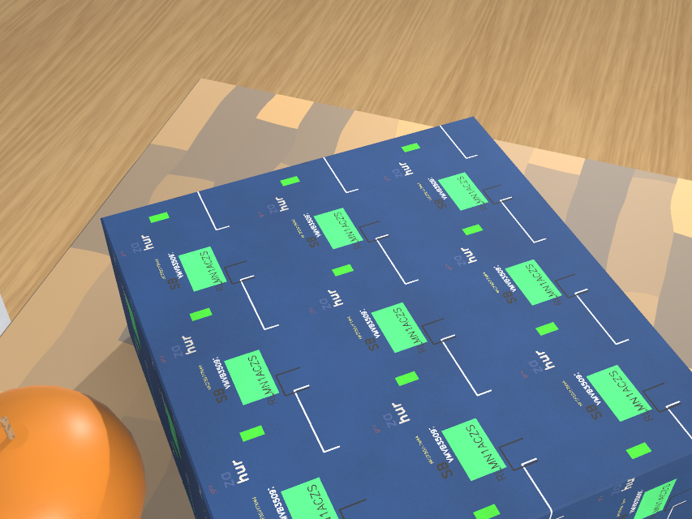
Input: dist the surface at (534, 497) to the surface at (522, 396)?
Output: 40 mm.
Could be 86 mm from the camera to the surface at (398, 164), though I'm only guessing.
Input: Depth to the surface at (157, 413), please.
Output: 427 mm.
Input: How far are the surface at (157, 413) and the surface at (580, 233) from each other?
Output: 238 mm.
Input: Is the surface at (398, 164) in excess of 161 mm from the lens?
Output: Yes.
